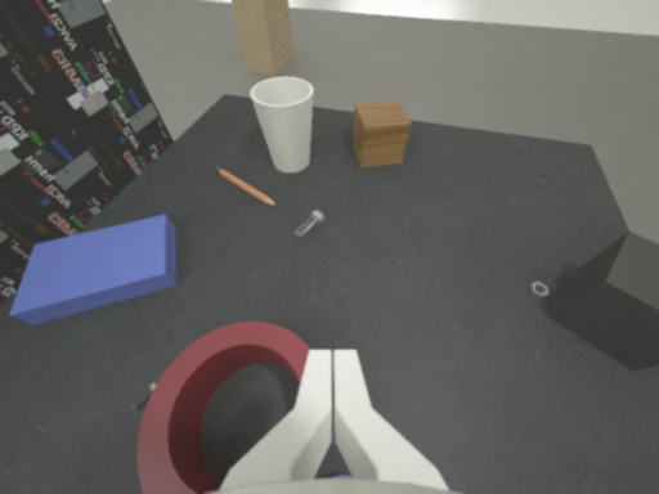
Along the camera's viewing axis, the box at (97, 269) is 247 mm out.
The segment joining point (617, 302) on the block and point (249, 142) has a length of 421 mm.
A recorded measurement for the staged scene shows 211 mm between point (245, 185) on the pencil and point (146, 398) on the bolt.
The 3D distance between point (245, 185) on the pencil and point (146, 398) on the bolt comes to 211 mm.
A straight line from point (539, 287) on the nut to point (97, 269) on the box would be 369 mm long.
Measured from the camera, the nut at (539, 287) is 237 mm away.
